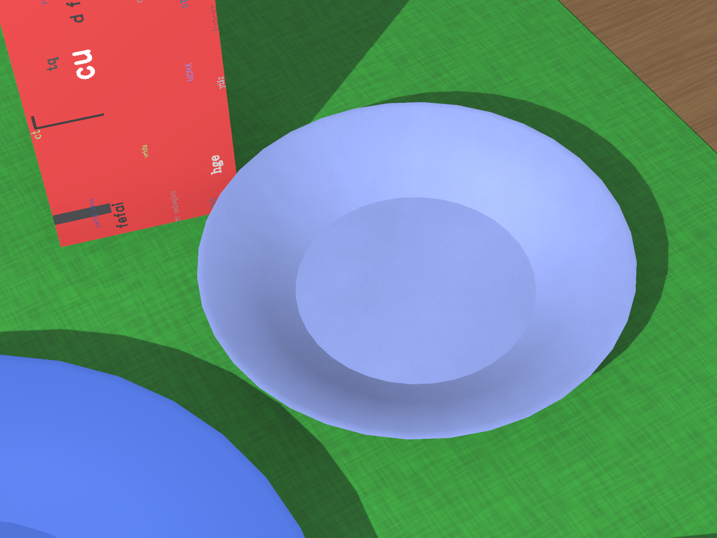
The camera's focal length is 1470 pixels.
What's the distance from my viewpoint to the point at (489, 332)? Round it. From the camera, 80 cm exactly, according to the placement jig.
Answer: 80 cm.
